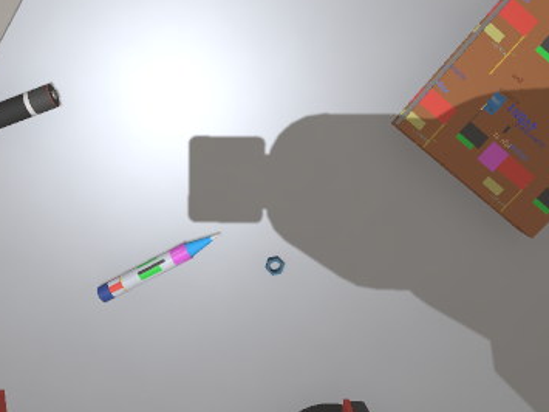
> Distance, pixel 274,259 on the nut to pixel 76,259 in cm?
15.9 cm
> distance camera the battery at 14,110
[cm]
37.7 cm
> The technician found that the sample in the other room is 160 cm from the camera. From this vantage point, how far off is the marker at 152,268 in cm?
42.2 cm
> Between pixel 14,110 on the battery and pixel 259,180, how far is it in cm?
18.8 cm
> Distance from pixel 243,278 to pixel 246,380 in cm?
9.2 cm
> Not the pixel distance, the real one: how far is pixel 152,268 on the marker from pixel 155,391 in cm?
11.7 cm
